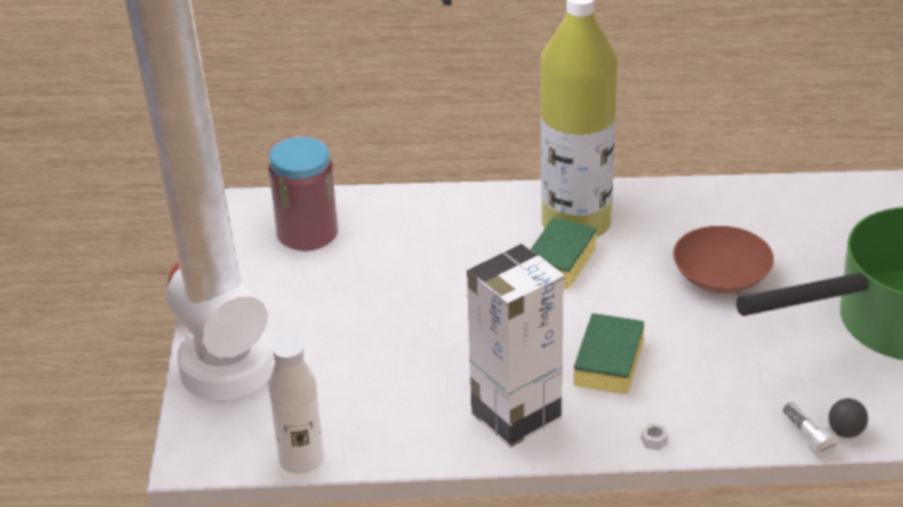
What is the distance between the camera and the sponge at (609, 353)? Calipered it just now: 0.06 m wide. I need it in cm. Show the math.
Actual size ≈ 6.0 cm, as given
Edge pixels: (579, 348), (637, 358)
Size in the image = √((637 − 579)² + (358 − 348)²) = 59 px
Focal length ≈ 1670 px
Depth = focal length × actual size / size in the image = 1670 × 6.0 / 59 = 169.8 cm
